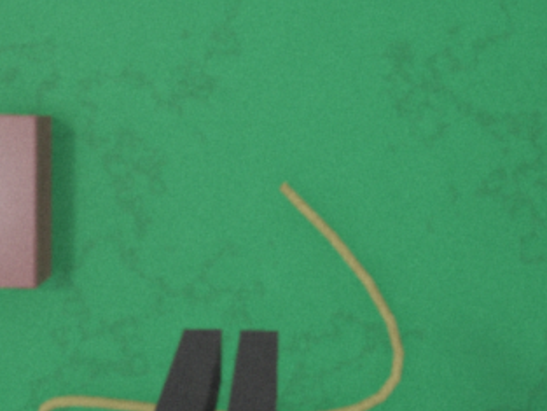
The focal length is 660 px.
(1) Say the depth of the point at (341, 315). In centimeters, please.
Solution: 35.5 cm.
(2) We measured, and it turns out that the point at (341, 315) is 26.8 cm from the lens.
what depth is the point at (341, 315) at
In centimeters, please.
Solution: 26.8 cm.
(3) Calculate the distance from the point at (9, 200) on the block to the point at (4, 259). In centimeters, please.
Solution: 2.2 cm.
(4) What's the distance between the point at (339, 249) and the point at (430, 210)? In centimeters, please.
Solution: 4 cm.
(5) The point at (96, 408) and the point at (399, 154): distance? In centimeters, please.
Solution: 15.6 cm.
